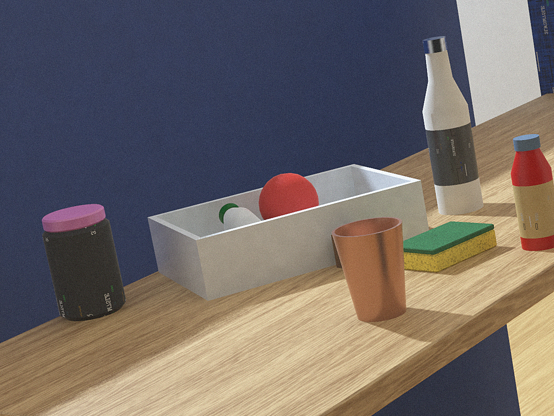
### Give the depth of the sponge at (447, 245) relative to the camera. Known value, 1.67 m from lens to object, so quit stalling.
1.67 m

